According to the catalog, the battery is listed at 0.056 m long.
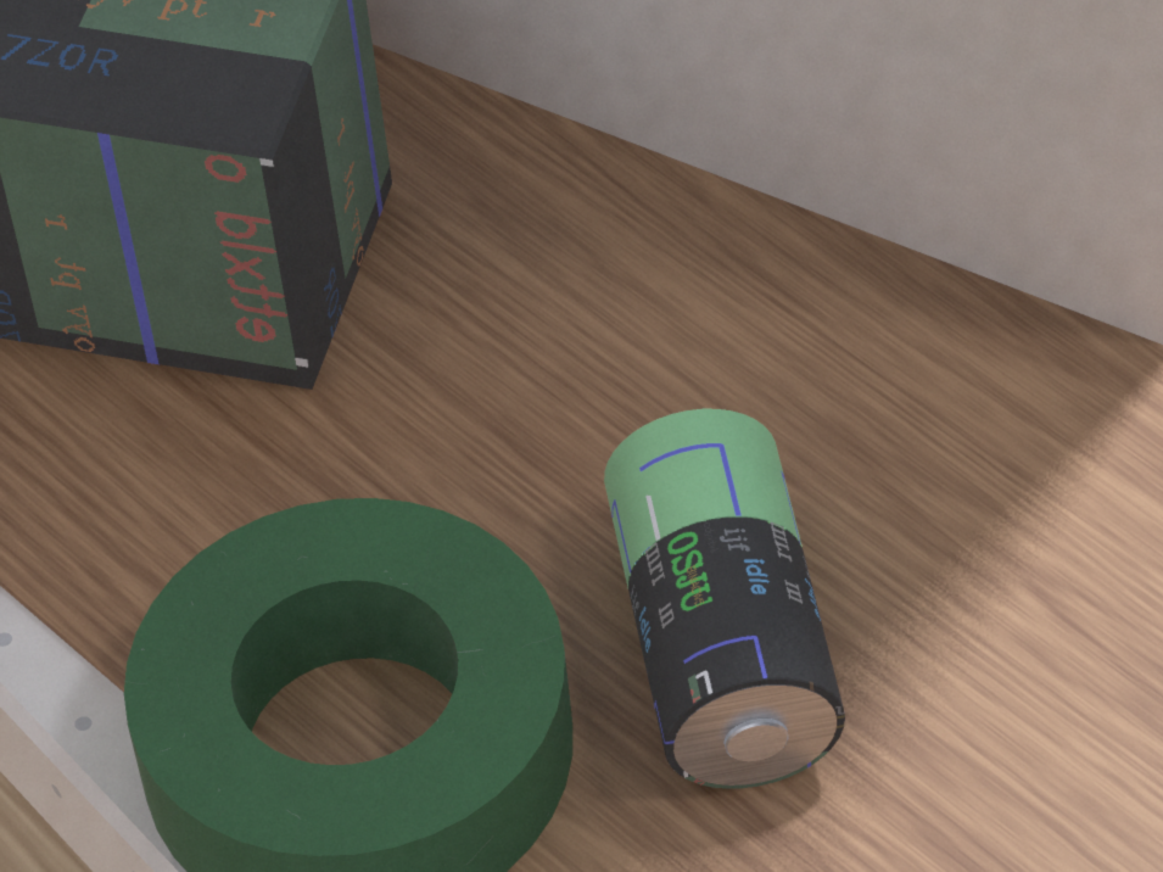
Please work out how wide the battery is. 0.025 m
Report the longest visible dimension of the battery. 0.056 m
